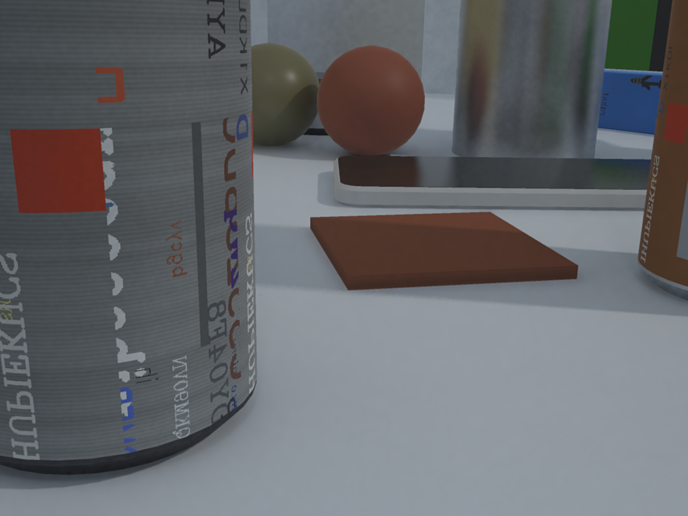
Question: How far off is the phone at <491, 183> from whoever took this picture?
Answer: 11.6 inches.

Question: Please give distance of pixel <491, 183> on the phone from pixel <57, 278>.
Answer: 8.6 inches.

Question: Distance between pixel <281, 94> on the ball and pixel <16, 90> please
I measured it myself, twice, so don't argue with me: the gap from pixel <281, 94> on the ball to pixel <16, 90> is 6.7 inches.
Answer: 6.7 inches.

